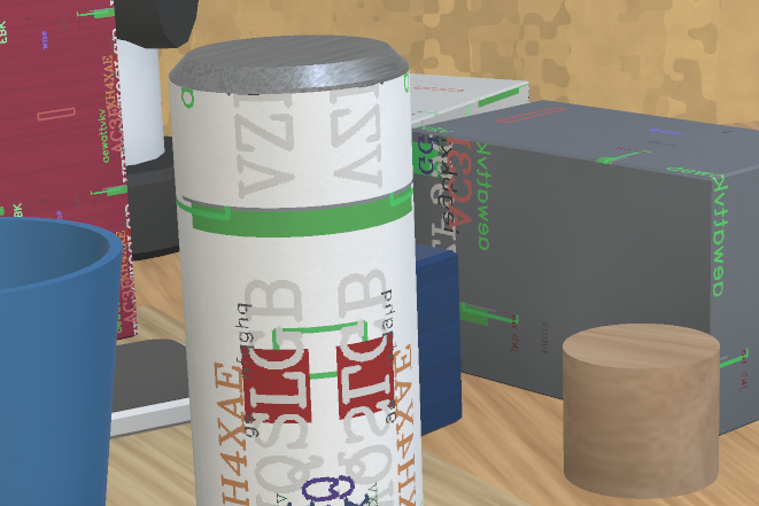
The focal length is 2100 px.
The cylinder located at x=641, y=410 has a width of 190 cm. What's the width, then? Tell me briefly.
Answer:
I think there's been a mix-up: it looks like 4.2 cm, not 190 cm.
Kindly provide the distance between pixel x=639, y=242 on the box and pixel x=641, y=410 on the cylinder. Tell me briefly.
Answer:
Estimated: 7 cm.
